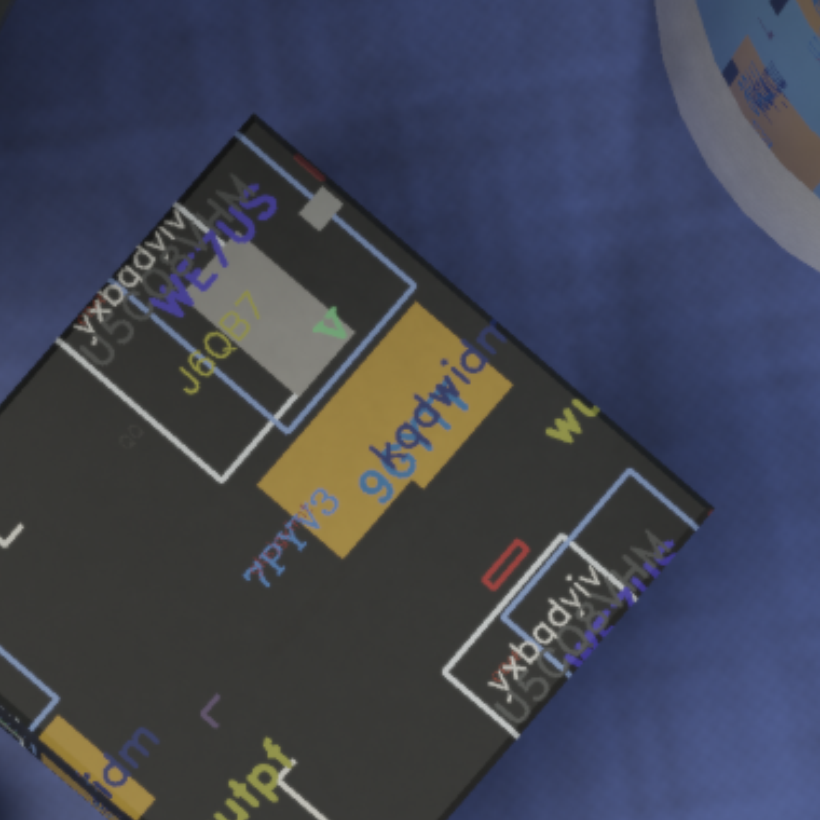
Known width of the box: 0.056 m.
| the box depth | 0.583 m |
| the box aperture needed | 0.056 m |
